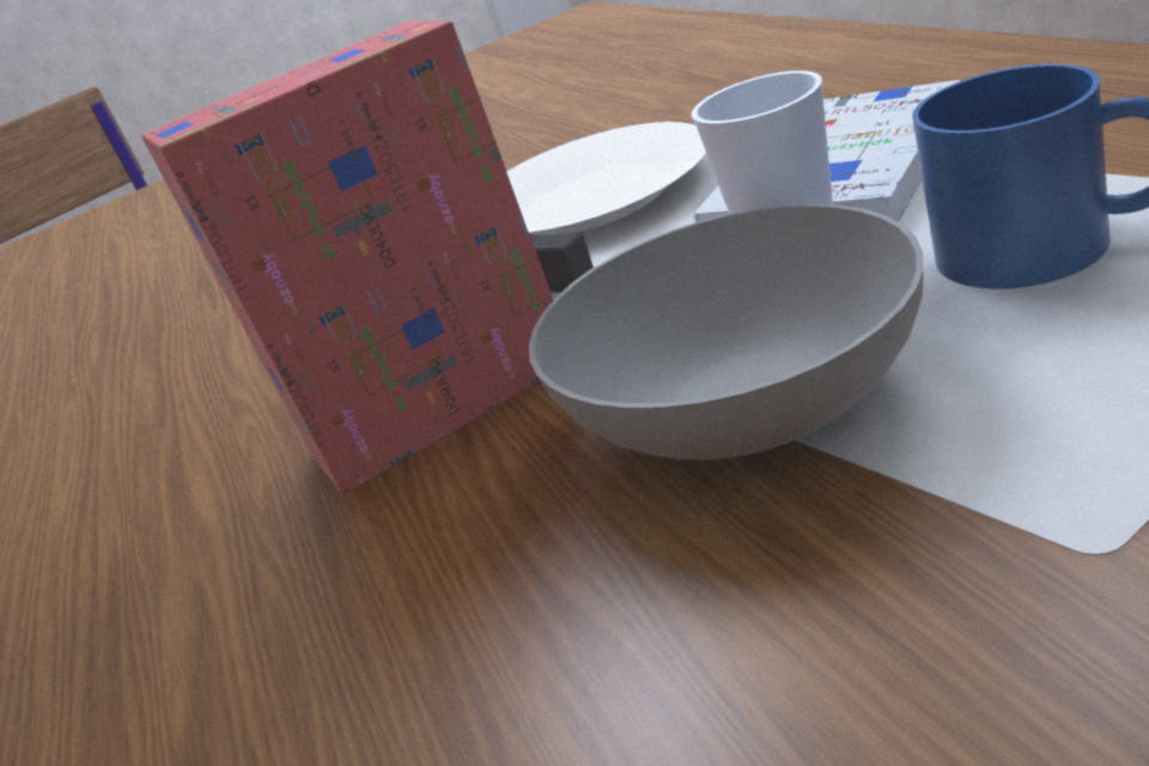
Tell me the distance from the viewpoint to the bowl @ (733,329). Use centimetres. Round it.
The bowl @ (733,329) is at a depth of 57 centimeters.
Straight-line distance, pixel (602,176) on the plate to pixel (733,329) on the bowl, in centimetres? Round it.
Taking depth into account, pixel (602,176) on the plate and pixel (733,329) on the bowl are 35 centimeters apart.
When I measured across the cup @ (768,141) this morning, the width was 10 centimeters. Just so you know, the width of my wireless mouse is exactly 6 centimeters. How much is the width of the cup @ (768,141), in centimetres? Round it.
Measured across, the cup @ (768,141) comes to 10 centimeters.
